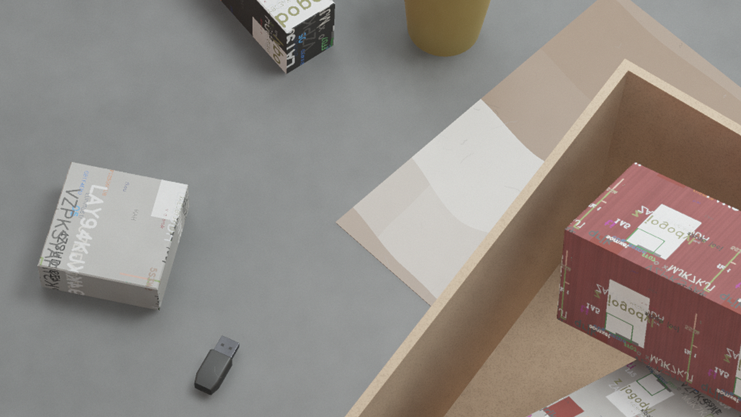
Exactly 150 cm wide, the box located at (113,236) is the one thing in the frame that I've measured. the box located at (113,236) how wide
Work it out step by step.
150 cm can't be right, so I'll go by the picture.
Distance from the camera ≈ 138.5 cm
Edges: (51, 223), (176, 248)
Span in the image = sqrt((176 - 51)^2 + (248 - 223)^2) = 127 px
Focal length ≈ 2290 px
Physical span = distance from the camera * span in the image / focal length = 138.5 * 127 / 2290 = 7.7 cm
